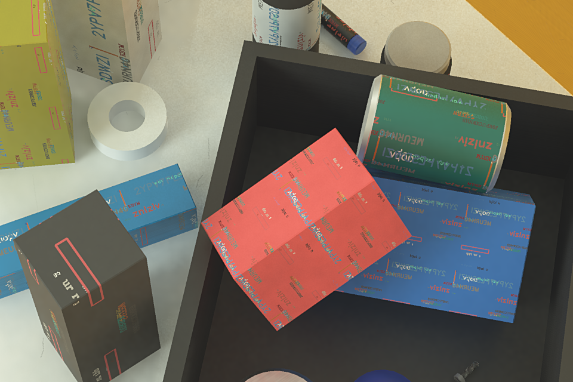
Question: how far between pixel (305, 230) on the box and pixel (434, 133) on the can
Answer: 14.3 cm.

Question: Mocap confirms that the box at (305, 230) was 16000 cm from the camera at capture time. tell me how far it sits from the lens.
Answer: I think there's been a mix-up: it looks like 113.2 cm, not 16000 cm.

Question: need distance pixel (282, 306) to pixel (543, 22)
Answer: 70 cm.

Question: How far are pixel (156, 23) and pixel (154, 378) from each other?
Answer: 32.2 cm.

